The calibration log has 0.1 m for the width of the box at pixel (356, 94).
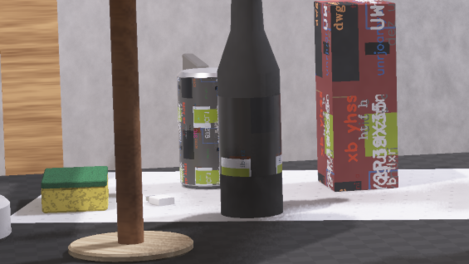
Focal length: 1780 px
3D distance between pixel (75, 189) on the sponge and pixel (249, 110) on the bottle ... 0.2 m
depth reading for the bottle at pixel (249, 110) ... 1.9 m
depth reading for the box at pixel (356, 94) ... 2.1 m
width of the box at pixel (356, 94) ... 0.1 m
